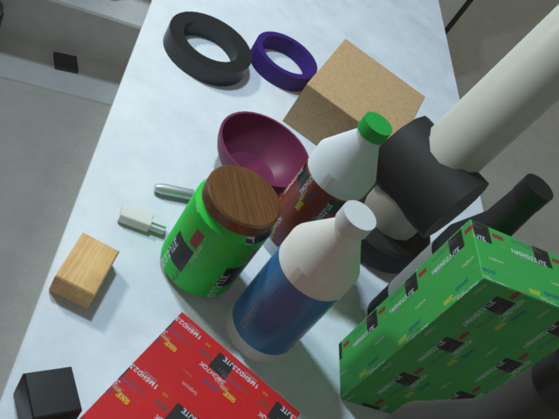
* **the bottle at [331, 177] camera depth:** 65.4 cm.
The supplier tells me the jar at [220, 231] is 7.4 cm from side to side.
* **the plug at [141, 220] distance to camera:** 66.6 cm.
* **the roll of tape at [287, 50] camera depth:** 99.9 cm.
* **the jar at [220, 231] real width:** 7.4 cm.
